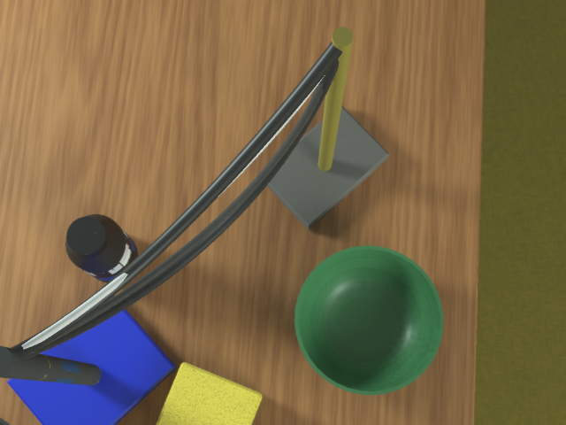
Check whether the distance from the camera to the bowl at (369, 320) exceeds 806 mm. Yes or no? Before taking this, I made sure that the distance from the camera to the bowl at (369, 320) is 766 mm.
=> no
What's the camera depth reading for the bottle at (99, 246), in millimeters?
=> 684
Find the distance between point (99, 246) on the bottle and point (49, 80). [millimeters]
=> 213
